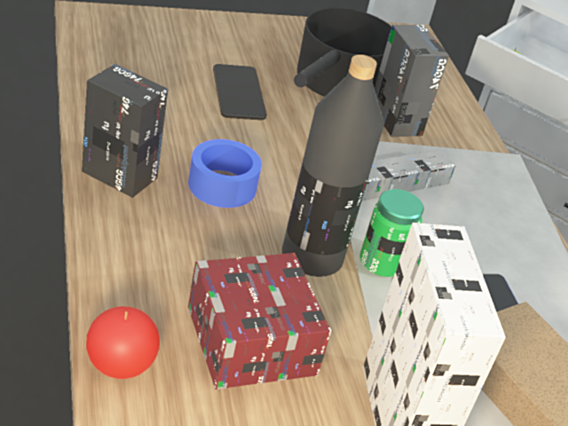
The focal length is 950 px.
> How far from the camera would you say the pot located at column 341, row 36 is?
1744 mm
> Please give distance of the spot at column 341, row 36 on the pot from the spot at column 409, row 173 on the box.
412 mm
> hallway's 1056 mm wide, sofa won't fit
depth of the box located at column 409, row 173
1440 mm
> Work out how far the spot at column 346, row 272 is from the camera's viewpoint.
1299 mm
